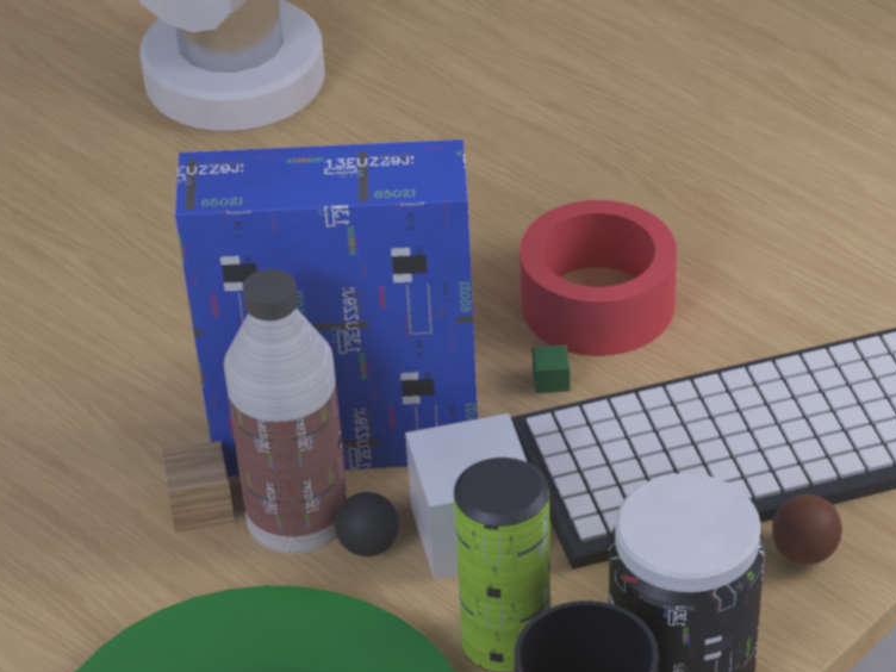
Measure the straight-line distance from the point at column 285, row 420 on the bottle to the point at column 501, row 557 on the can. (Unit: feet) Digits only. 0.5
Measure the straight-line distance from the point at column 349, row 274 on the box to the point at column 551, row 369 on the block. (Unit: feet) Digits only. 0.6
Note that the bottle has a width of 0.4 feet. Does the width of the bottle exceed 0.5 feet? No
